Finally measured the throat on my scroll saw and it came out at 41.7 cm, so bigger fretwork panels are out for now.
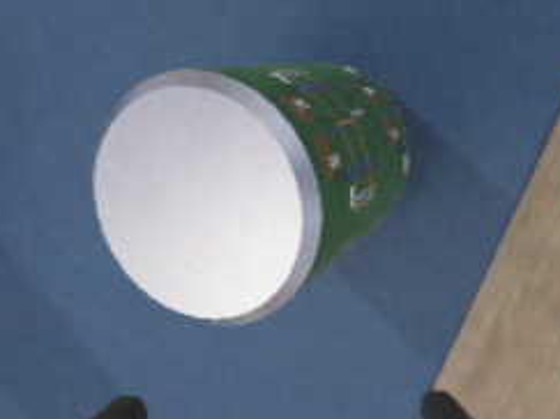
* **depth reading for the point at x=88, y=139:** 33.7 cm
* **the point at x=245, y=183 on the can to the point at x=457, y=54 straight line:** 12 cm
